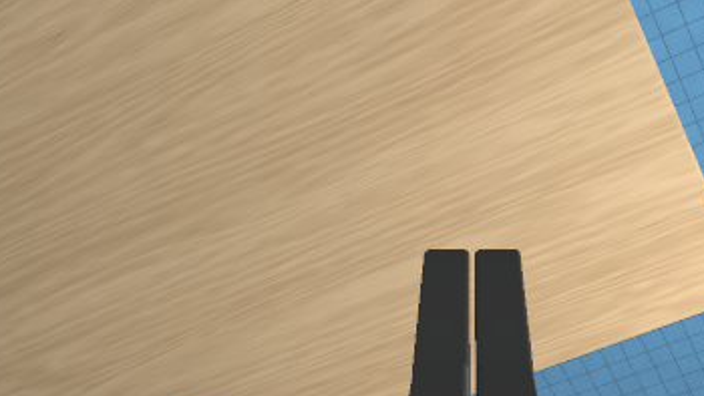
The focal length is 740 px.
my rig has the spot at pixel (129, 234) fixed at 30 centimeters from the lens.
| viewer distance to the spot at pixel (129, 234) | 30 centimeters |
